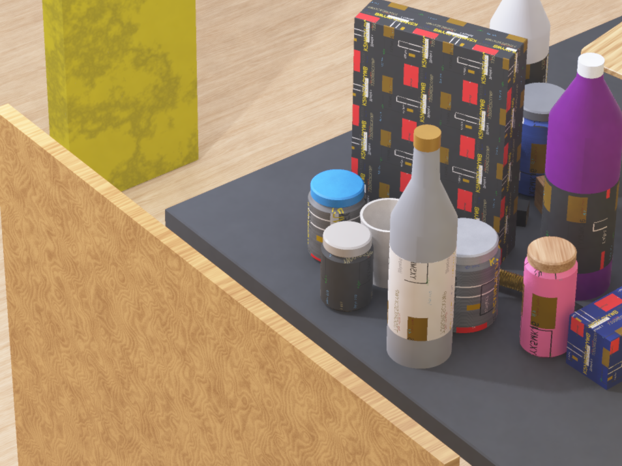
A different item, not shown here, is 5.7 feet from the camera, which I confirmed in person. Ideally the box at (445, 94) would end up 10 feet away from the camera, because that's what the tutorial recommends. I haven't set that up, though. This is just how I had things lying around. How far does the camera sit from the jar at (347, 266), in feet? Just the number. 10.4
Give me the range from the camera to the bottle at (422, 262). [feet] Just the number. 10
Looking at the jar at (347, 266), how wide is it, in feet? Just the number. 0.2
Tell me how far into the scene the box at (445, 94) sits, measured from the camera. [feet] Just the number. 10.5
